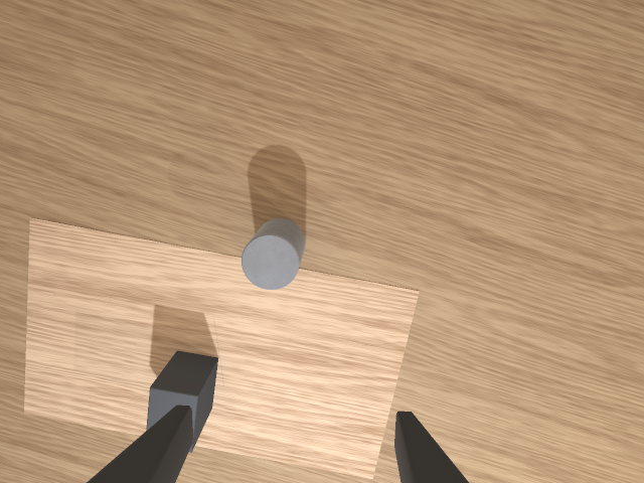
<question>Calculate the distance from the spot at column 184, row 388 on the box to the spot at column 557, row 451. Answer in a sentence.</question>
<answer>It comes to 0.402 m.</answer>
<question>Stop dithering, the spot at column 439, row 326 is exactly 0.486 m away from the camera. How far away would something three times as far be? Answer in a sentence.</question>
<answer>That comes to 1.458 m.</answer>
